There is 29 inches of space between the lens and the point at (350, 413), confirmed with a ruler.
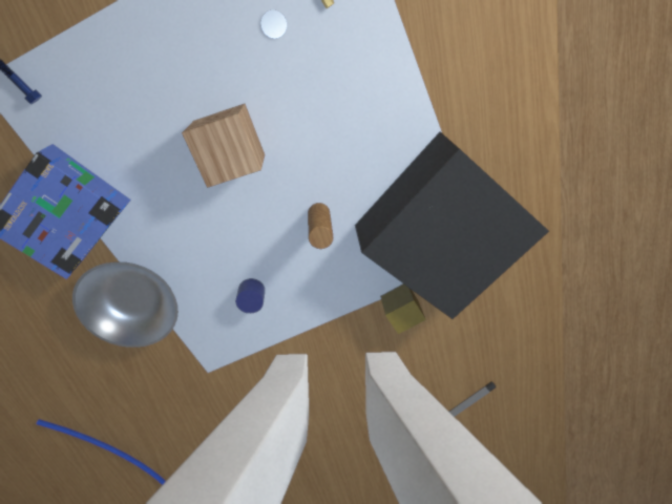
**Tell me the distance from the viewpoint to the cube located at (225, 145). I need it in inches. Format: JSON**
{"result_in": 18.6}

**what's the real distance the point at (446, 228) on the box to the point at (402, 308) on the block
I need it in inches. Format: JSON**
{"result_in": 5.2}

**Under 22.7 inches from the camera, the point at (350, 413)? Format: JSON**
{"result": false}

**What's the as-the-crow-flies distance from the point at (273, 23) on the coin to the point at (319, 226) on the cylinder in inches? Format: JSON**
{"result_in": 8.3}

